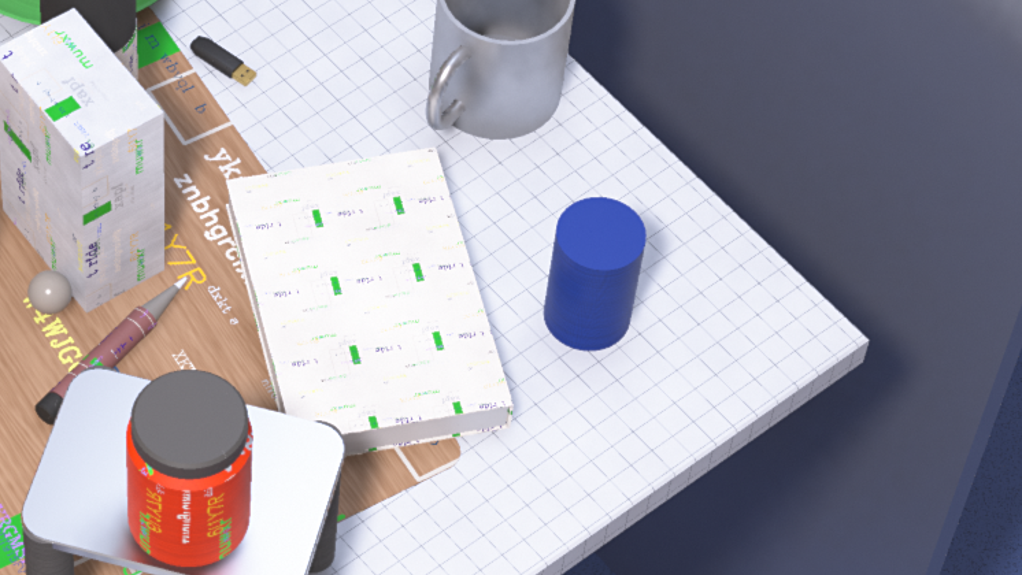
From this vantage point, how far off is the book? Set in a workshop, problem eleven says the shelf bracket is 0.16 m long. 2.15 m
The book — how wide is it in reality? 0.14 m
